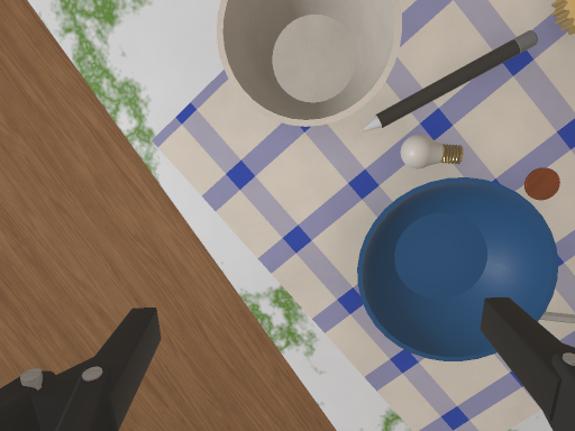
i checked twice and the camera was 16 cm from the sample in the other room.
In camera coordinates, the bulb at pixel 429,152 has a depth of 24.4 cm.
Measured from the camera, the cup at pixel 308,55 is 25.4 cm away.
